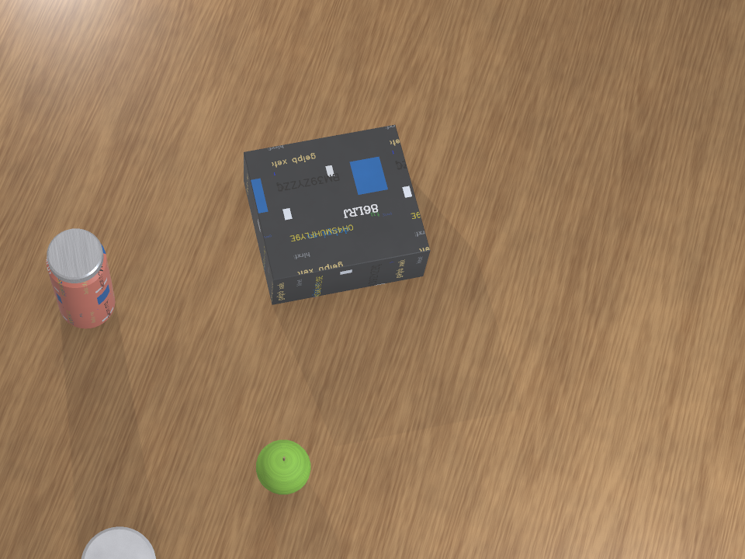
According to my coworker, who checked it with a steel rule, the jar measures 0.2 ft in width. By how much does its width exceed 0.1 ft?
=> 0.1 ft
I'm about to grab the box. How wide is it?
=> 0.6 ft
